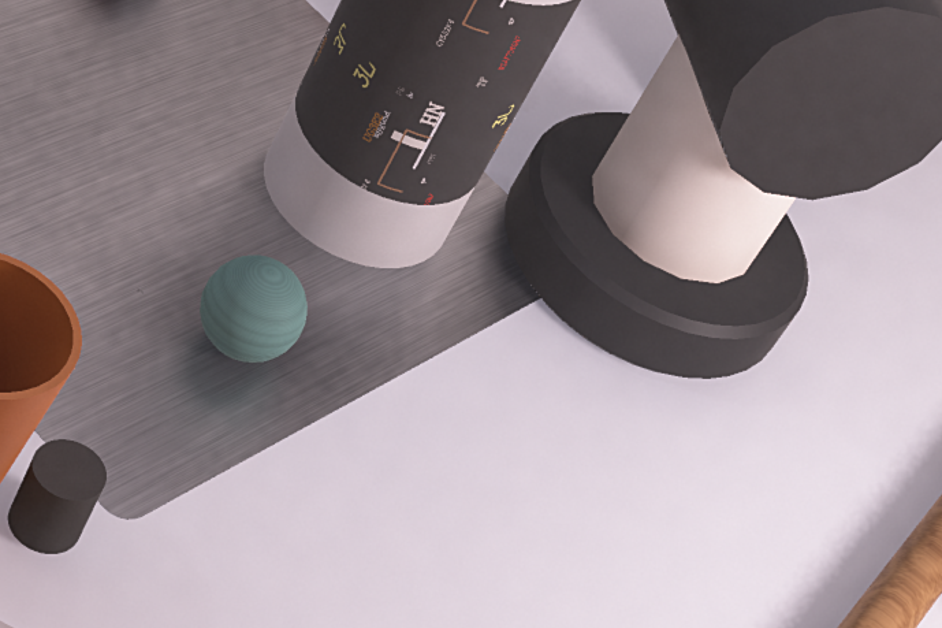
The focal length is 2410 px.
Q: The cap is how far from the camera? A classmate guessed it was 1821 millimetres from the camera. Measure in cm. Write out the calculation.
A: Real span ≈ 4.1 cm
Edges: (32, 550), (80, 444)
Span in pixels = sqrt((80 - 32)^2 + (550 - 444)^2) = 116 px
Distance from the camera = focal length * real span / span in pixels = 2410 * 4.1 / 116 = 85.2 cm
